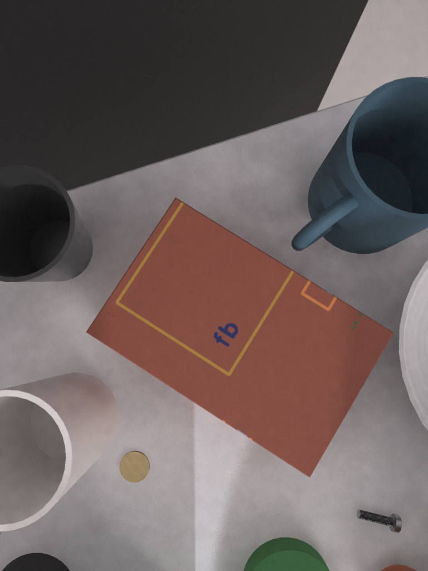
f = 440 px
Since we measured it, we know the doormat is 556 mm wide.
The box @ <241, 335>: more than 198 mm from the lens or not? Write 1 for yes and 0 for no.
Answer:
1
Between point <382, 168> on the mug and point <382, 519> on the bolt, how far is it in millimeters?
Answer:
I get 256 mm.
